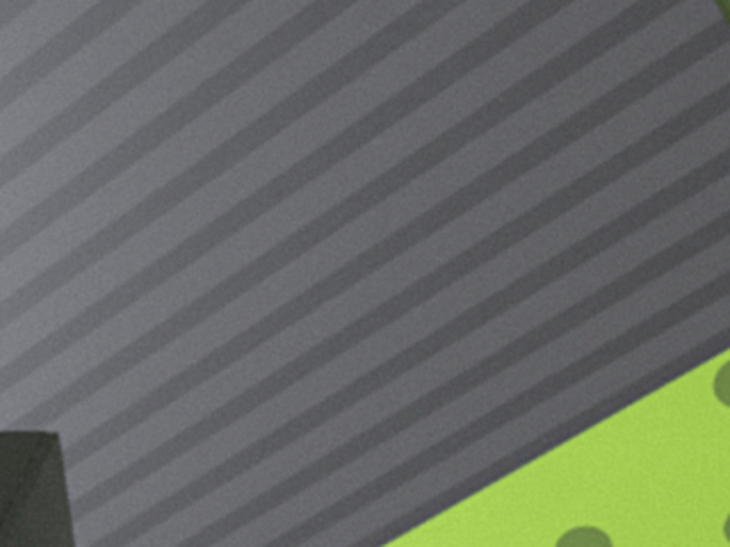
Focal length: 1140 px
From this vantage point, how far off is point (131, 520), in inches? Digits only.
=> 15
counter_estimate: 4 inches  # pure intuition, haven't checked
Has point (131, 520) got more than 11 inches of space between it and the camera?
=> yep
